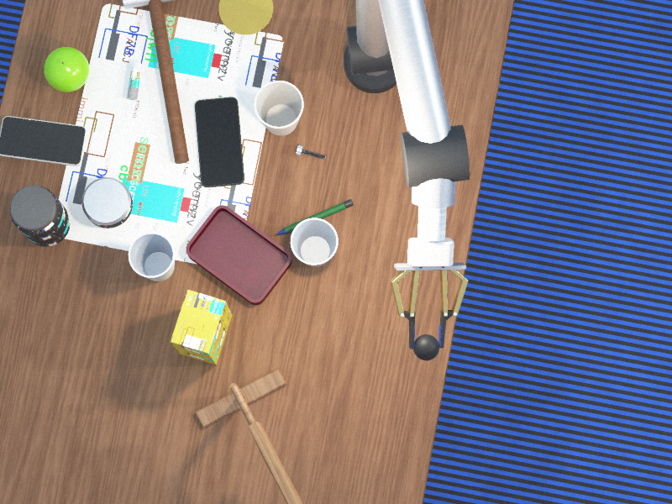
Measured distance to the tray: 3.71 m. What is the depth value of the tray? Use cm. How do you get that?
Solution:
Distance from the camera ≈ 371.0 cm (as stated)
So the depth is 371.0 cm.
